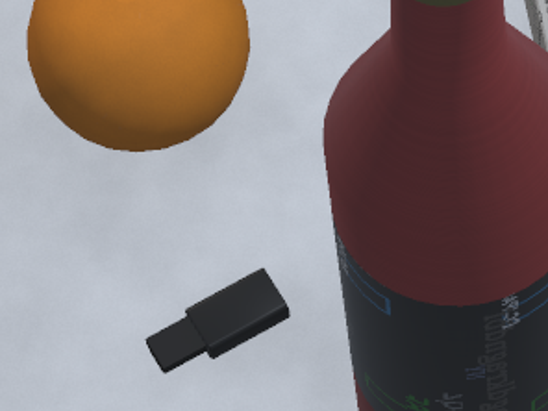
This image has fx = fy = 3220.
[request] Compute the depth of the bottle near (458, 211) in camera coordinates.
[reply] 35.5 inches
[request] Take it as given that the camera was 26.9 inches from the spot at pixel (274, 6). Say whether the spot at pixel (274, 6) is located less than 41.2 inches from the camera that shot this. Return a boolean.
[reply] true
